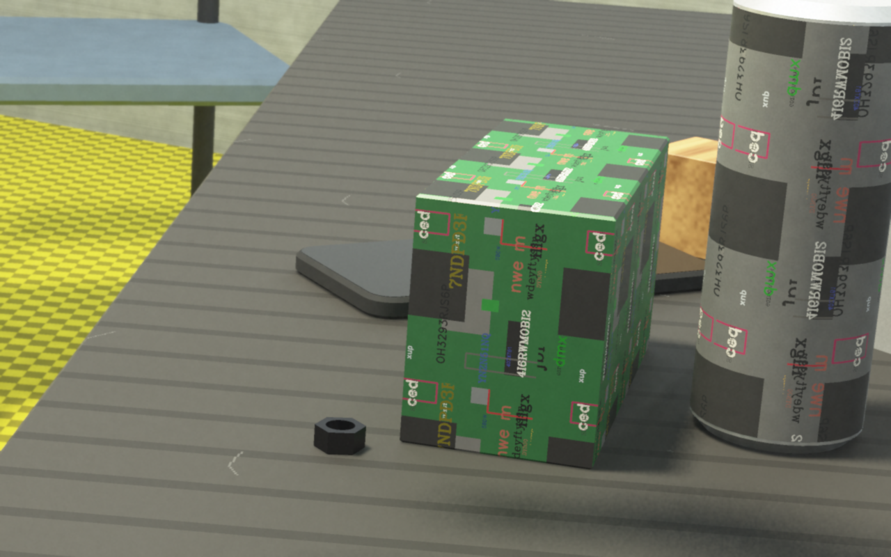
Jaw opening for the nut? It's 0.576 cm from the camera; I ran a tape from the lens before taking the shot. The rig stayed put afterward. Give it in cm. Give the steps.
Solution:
0.576 cm can't be right, so I'll go by the picture.
Depth ≈ 57.6 cm
Opposite edges: (314, 434), (364, 437)
Size in pixels = √((364 - 314)² + (437 - 434)²) = 50 px
Focal length ≈ 2020 px
Real size = depth × size in pixels / focal length = 57.6 × 50 / 2020 = 1.4 cm
